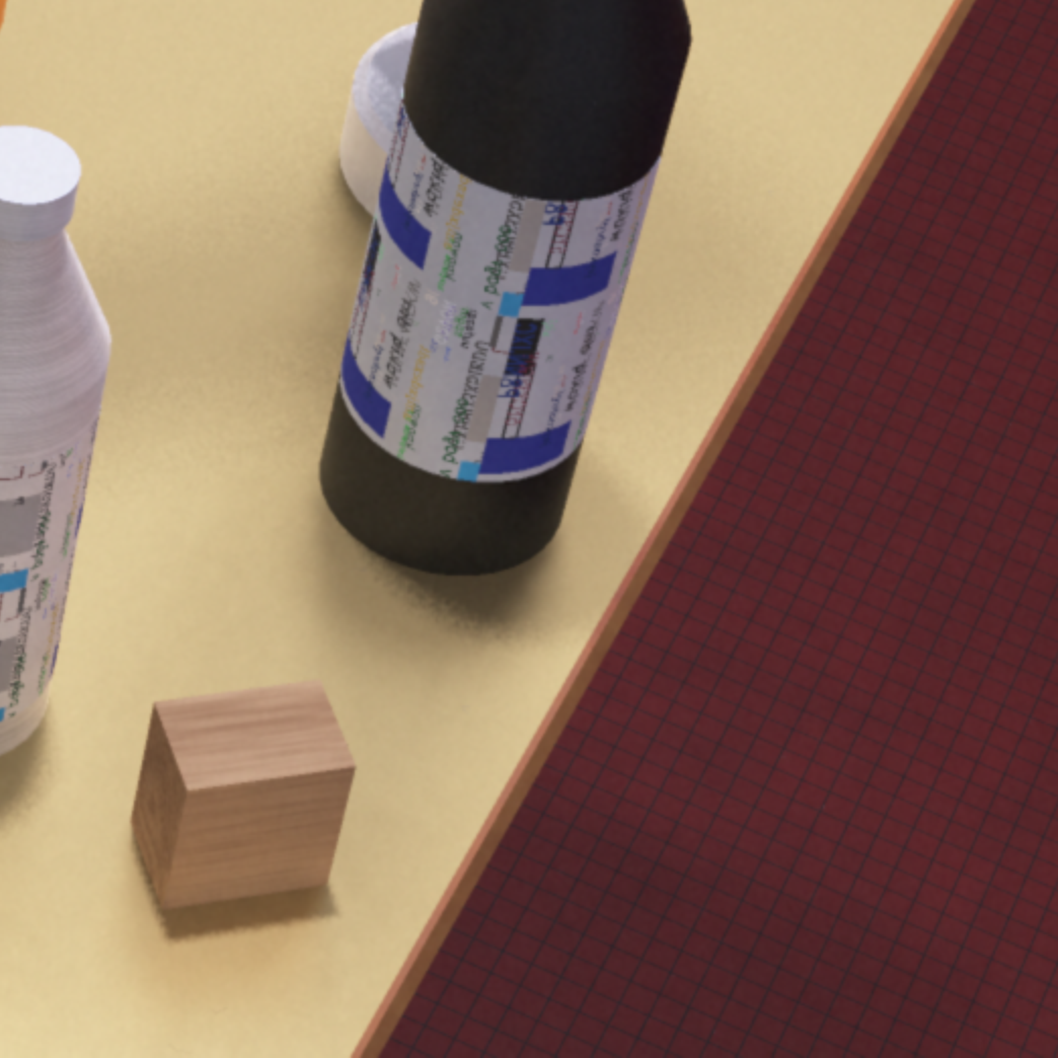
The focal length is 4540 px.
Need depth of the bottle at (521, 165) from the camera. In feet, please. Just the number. 4.1
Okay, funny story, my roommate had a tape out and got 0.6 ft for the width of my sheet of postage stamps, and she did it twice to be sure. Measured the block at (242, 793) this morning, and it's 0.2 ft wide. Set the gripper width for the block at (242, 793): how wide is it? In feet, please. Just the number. 0.2
